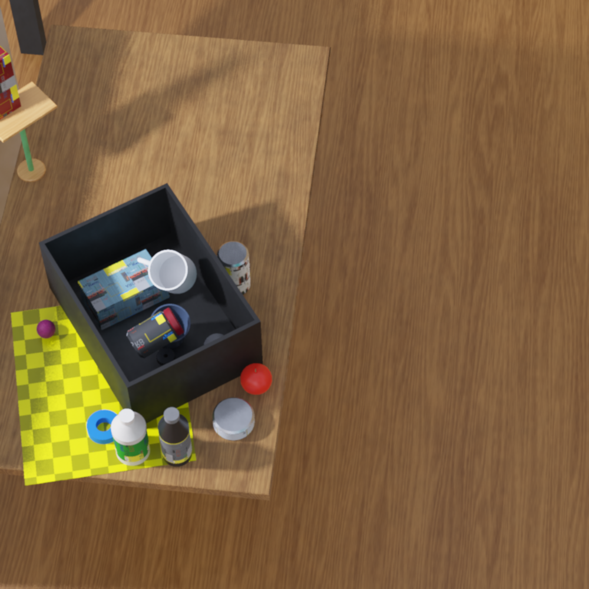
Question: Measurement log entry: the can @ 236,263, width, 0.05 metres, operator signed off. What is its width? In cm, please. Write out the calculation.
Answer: True span: about 5.0 cm, as given
There's nothing to calculate: the width is 5.0 cm.
